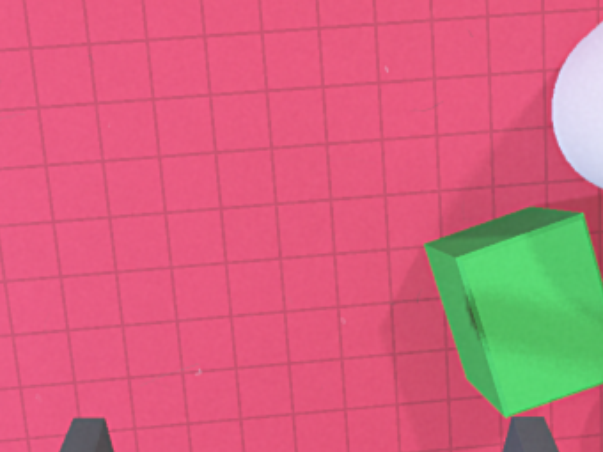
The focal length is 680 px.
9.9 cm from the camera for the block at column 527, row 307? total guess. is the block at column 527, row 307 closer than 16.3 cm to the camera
no
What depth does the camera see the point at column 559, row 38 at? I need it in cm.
23.2 cm
